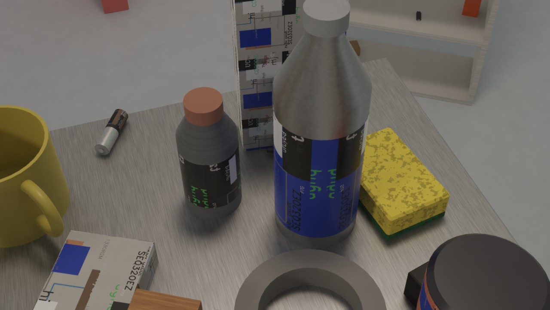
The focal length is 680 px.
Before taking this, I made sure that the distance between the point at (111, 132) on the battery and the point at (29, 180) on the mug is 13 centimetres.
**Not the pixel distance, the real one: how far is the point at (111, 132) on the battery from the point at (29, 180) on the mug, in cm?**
13 centimetres

